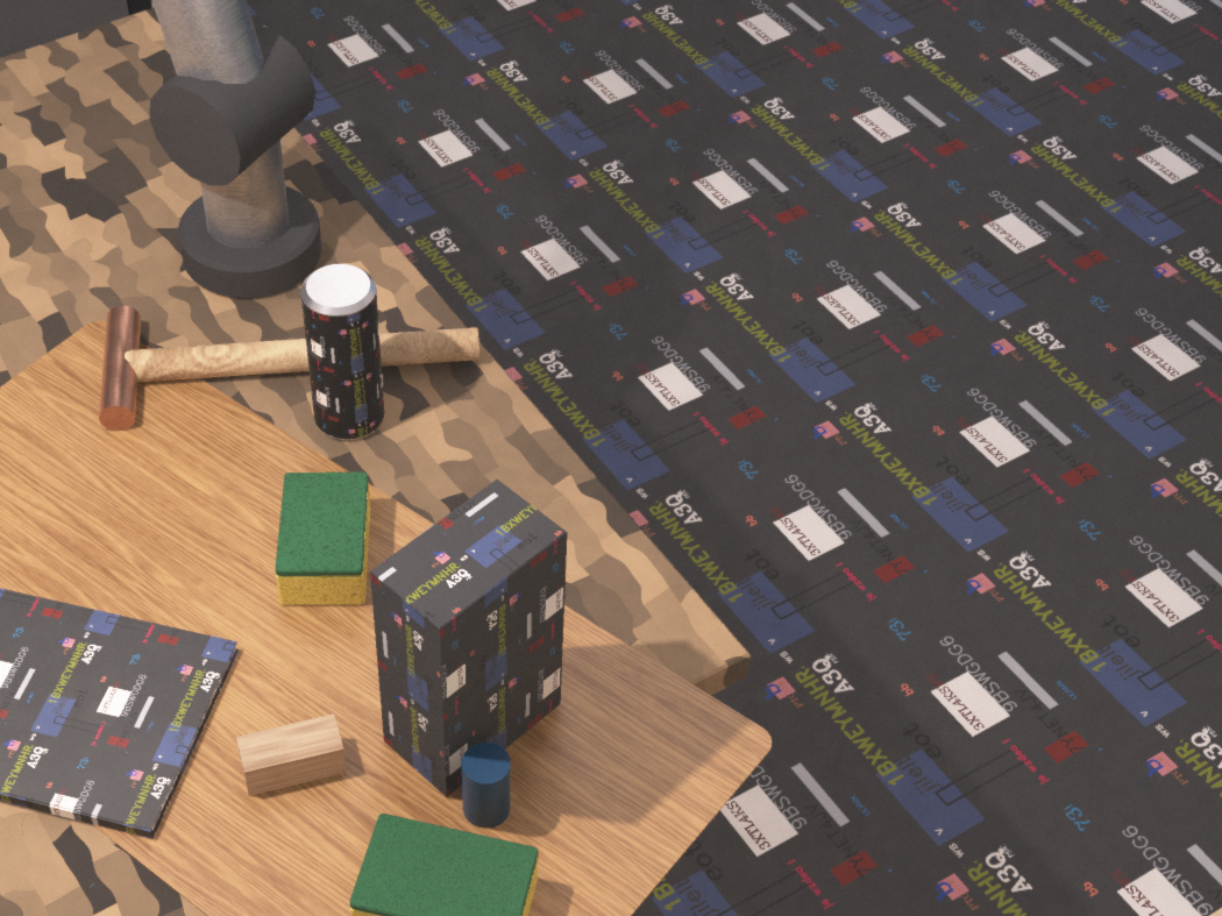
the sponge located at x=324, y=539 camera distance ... 1268 millimeters
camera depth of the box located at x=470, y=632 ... 1073 millimeters
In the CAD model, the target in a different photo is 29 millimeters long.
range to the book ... 1214 millimeters
